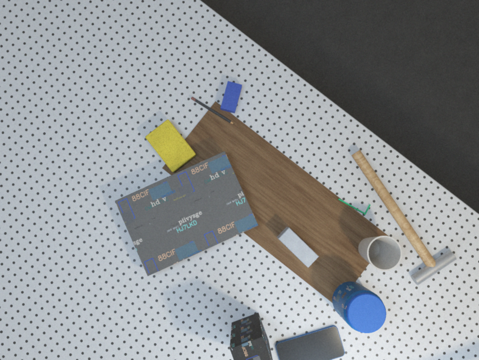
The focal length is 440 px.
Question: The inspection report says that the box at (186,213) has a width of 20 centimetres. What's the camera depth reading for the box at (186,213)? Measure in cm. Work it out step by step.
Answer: Physical size = 20.0 cm (your figure)
Opposite edges: (169, 176), (203, 250)
Apparent size = √((203 - 169)² + (250 - 176)²) = 81 px
Depth = focal length · physical size / apparent size = 440 · 20.0 / 81 = 108.6 cm
